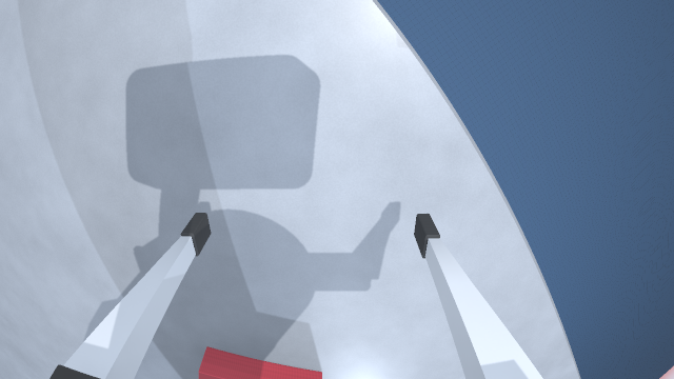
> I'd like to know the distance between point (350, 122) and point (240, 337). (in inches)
6 inches.
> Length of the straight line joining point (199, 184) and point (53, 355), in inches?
11.5 inches.
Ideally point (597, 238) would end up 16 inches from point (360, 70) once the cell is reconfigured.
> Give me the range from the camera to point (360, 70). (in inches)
5.2 inches.
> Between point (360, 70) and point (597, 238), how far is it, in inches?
63.3 inches.
